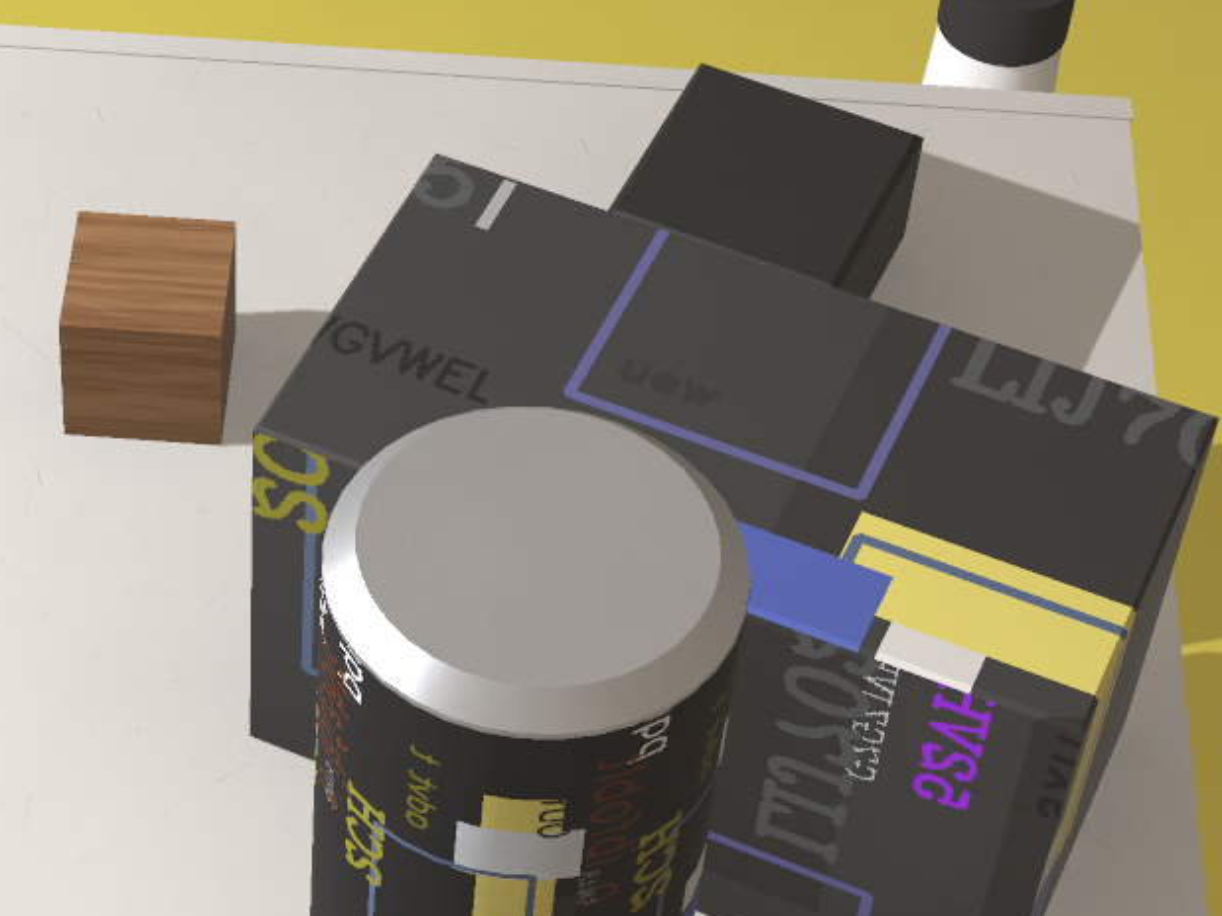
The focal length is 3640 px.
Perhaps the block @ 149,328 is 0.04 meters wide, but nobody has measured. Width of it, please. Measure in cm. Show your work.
Depth ≈ 61.7 cm
Endpoints: (59, 321), (233, 333)
Size in the image = √((233 − 59)² + (333 − 321)²) = 174 px
Real size = depth × size in the image ÷ focal length = 61.7 × 174 ÷ 3640 = 2.9 cm
